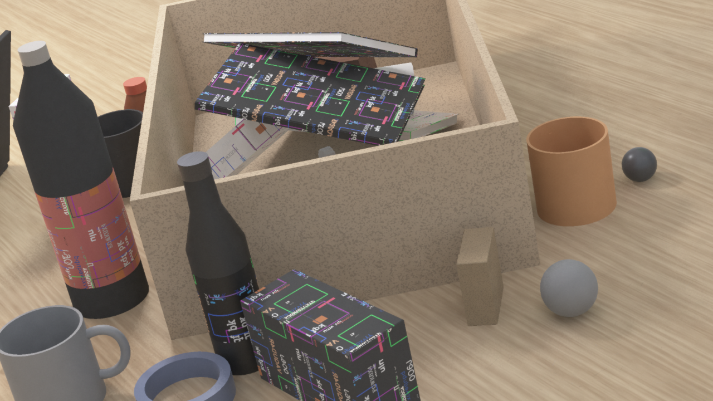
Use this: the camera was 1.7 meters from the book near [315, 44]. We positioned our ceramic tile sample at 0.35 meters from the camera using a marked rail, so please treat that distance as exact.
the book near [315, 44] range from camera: 1.7 meters.
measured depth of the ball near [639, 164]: 1.61 meters.
